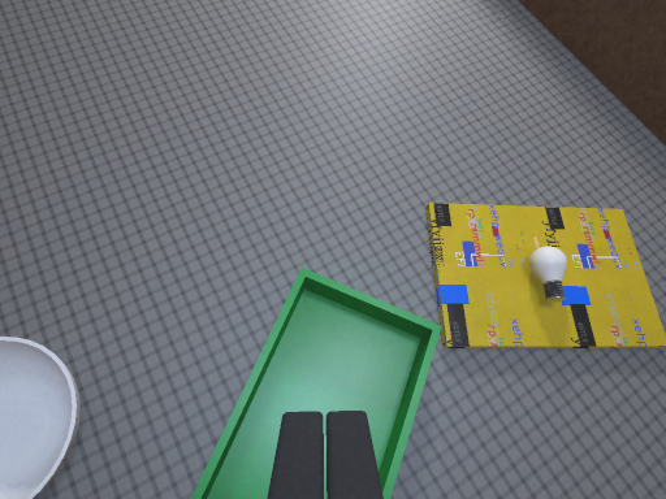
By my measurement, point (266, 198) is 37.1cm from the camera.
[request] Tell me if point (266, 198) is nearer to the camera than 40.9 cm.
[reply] Yes
